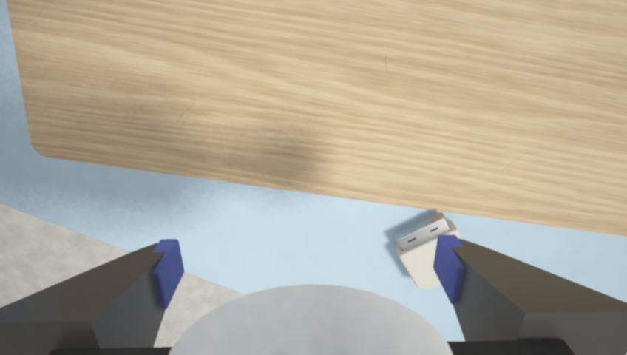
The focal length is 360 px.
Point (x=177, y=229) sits 22cm from the camera.
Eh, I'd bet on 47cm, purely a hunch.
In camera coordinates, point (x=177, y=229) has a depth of 22cm.
